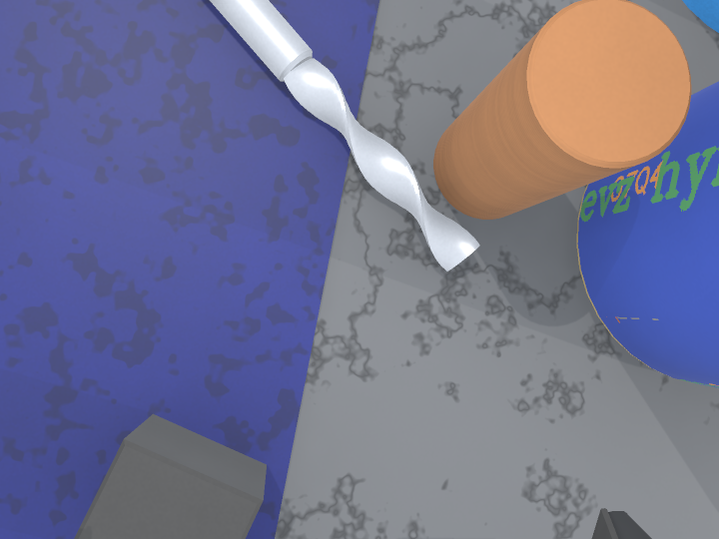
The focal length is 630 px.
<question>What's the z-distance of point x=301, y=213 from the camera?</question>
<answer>0.158 meters</answer>
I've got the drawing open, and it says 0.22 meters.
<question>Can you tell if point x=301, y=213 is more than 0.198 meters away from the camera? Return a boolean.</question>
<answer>True</answer>
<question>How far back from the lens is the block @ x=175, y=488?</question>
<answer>0.171 meters</answer>
